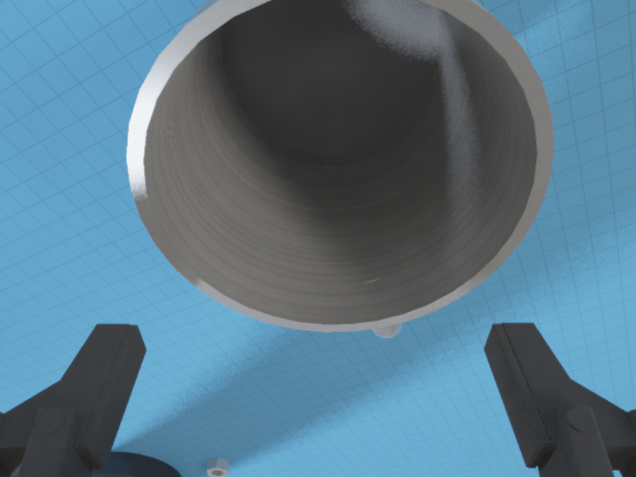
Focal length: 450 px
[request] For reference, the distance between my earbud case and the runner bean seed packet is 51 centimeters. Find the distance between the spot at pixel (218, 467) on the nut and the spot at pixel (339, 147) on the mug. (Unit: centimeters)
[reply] 29.2 centimetres
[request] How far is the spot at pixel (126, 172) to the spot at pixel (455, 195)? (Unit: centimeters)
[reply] 14.2 centimetres
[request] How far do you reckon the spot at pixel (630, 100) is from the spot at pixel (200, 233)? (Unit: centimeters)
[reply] 17 centimetres
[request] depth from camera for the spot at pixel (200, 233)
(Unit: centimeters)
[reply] 11.3 centimetres
